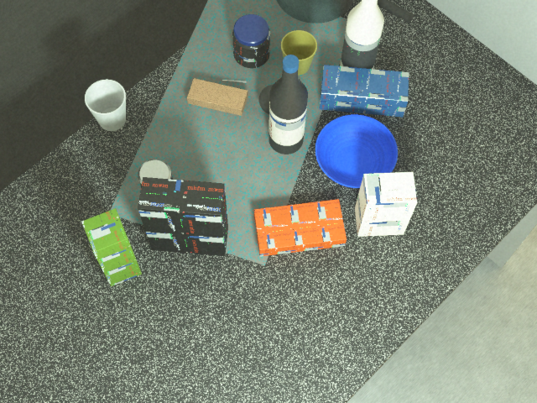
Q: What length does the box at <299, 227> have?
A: Estimated 18 centimetres.
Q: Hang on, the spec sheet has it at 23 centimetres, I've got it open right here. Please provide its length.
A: Using the given value, 23 centimetres.
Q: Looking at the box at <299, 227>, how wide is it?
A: 13 centimetres wide.
